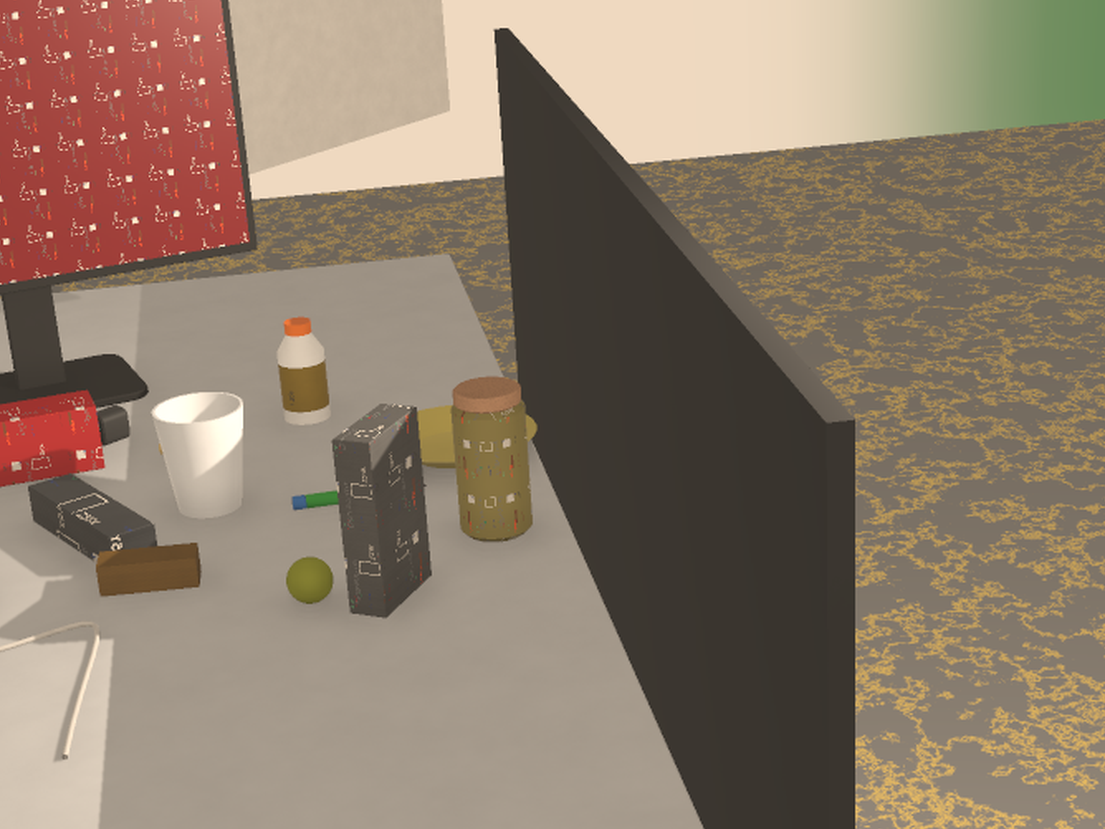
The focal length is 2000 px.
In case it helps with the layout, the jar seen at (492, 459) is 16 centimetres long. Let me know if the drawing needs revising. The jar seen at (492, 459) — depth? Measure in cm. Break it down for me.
Real size ≈ 16.0 cm (your figure)
Opposite edges: (486, 377), (497, 542)
Apparent size = √((497 - 486)² + (542 - 377)²) = 165 px
Depth = focal length × real size / apparent size = 2000 × 16.0 / 165 = 193.9 cm
